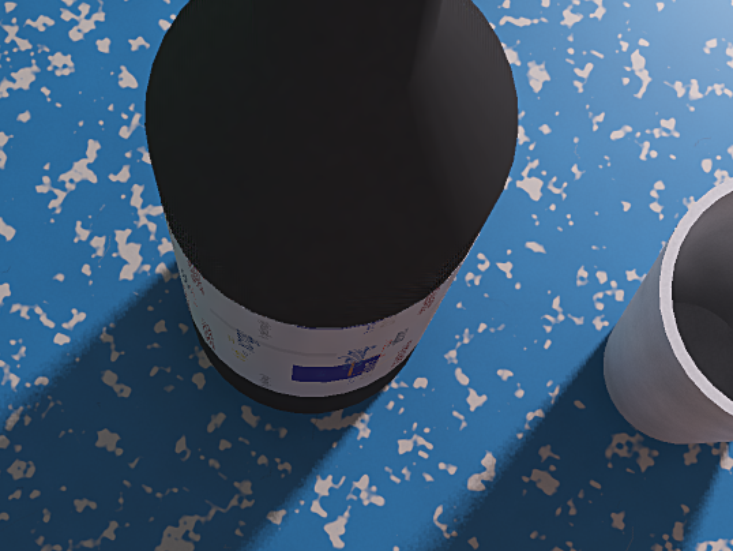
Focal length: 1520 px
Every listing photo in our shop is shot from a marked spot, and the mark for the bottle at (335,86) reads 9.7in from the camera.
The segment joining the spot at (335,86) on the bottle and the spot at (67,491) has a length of 10.2in.
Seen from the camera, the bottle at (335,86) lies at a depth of 9.7in.
